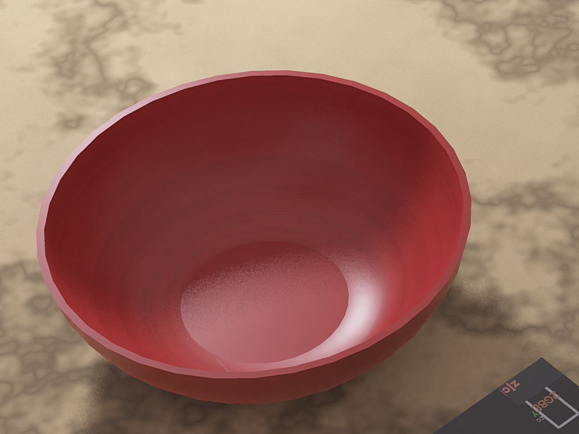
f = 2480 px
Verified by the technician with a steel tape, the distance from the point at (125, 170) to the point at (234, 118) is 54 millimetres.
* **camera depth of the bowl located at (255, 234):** 1080 millimetres.
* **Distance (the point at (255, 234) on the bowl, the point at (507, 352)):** 128 millimetres.
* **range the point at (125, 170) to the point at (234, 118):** 54 millimetres.
